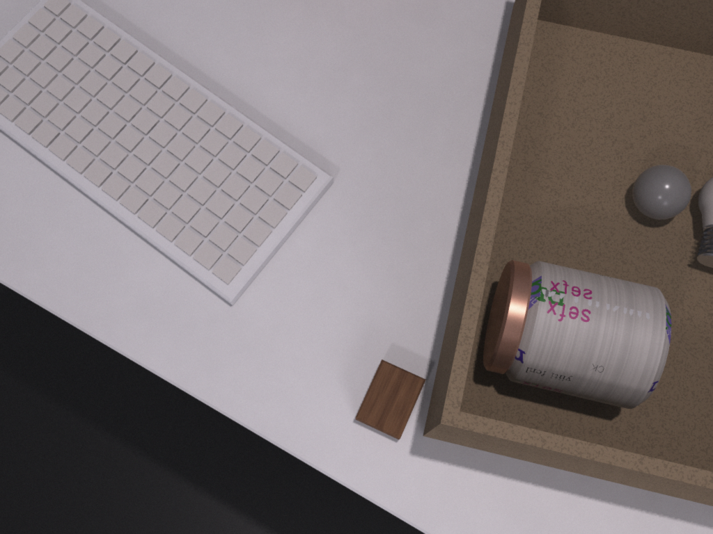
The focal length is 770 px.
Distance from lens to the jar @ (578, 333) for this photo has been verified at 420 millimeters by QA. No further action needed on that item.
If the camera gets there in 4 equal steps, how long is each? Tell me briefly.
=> Going by the figure you gave, it's 105 millimeters.
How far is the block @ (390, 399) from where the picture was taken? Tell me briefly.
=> 468 millimeters.
